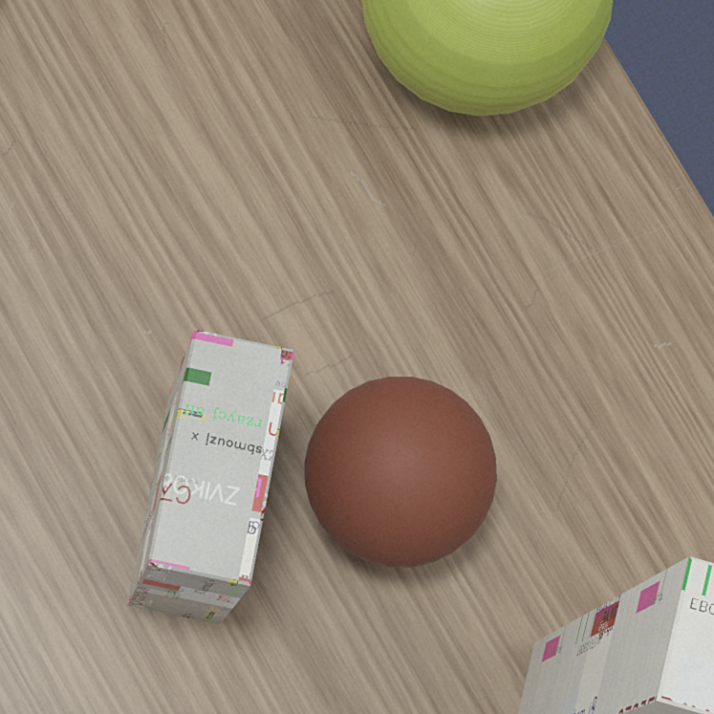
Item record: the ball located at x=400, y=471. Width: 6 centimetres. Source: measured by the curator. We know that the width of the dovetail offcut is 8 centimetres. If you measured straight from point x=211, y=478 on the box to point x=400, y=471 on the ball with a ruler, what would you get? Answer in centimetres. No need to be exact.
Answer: Measured in 3D, the distance from point x=211, y=478 on the box to point x=400, y=471 on the ball is 7 centimetres.
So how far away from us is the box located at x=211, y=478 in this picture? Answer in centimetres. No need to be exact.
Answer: The camera sees the box located at x=211, y=478 at a depth of 76 centimetres.
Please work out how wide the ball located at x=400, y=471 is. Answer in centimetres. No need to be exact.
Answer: The ball located at x=400, y=471 has a width of 6 centimetres.
